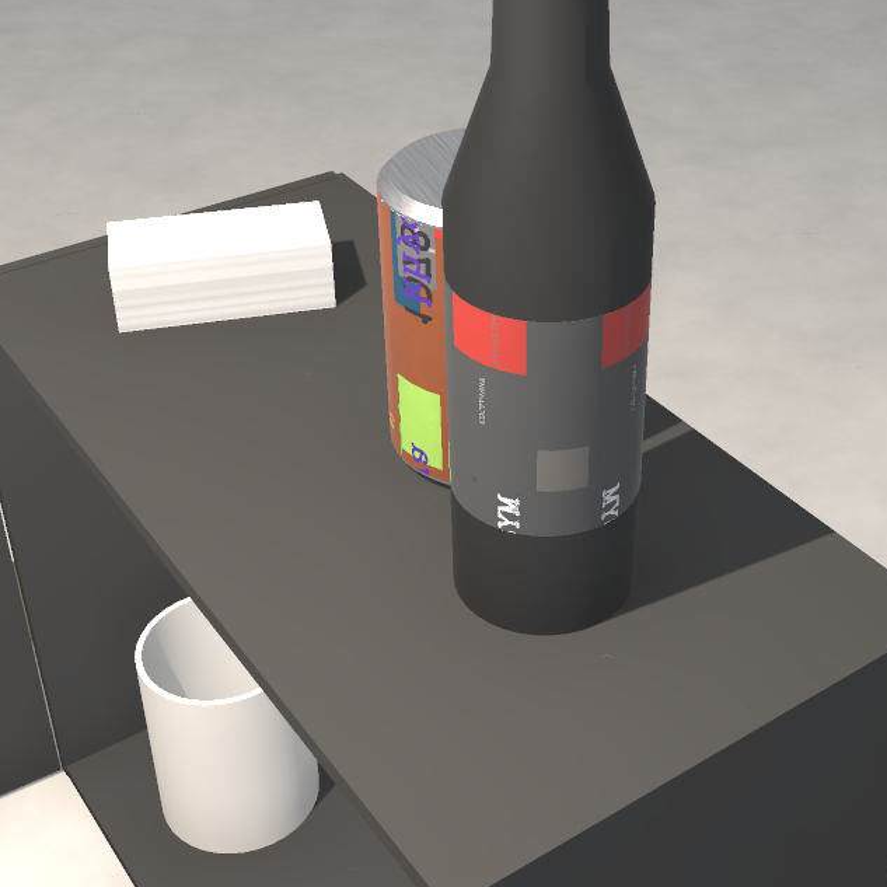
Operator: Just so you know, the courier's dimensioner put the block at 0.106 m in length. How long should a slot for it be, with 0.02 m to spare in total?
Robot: It works out to 0.126 m.
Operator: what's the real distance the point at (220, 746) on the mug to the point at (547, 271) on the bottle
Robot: Straight line: 0.496 m.
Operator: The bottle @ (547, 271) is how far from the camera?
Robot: The depth is 0.49 m.
